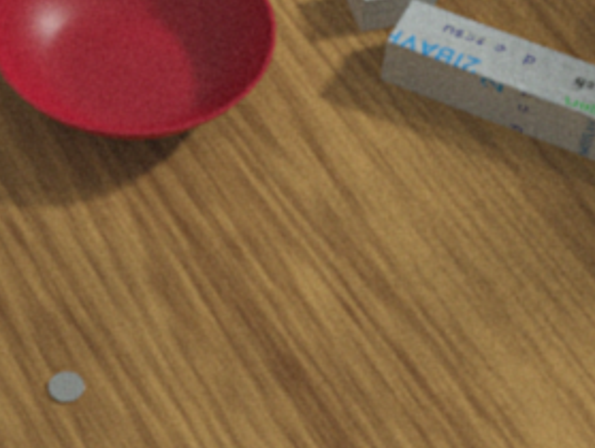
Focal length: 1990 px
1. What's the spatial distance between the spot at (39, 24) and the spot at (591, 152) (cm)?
Straight line: 35.5cm.
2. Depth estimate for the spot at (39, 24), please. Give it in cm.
The camera is 125.5cm from the spot at (39, 24).
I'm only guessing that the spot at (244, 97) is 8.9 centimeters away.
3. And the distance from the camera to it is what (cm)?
The depth is 119.1cm.
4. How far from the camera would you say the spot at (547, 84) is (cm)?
Roughly 122.3cm from the viewpoint.
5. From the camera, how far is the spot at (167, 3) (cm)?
That's 128.2cm.
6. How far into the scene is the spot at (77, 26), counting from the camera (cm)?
127cm or so.
